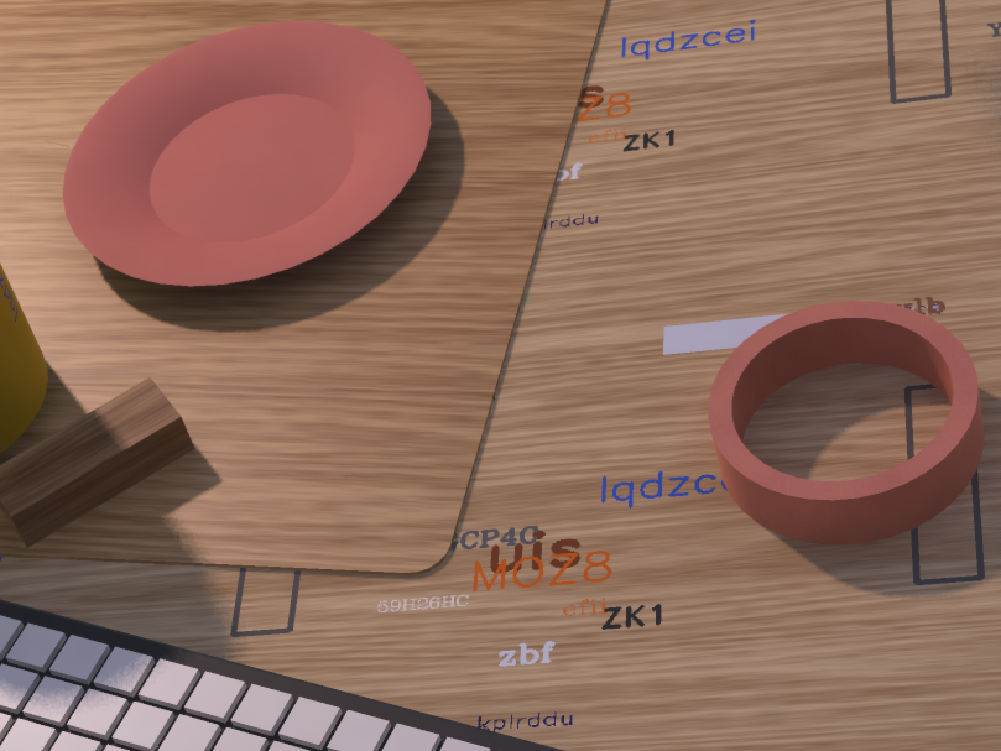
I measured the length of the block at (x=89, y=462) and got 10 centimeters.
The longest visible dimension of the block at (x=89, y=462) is 10 centimeters.
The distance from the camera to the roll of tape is 128 centimeters.
